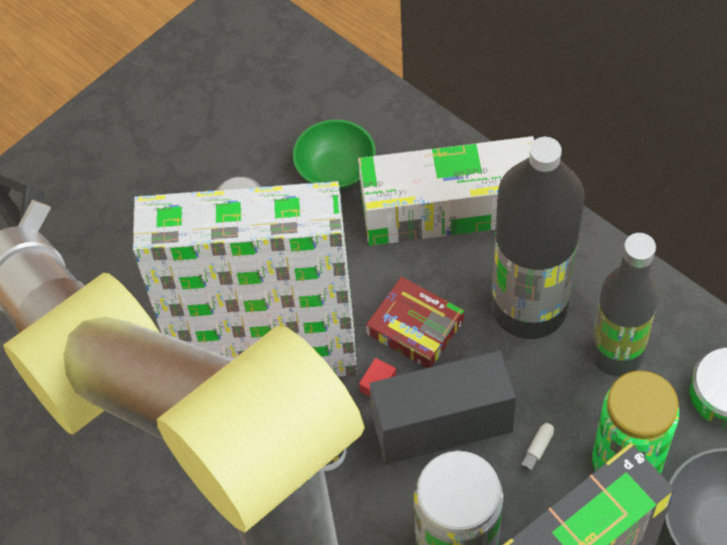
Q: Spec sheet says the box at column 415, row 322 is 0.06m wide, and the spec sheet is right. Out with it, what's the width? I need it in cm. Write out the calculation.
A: True span ~ 6.0 cm (from the question)
So the width is 6.0 cm.
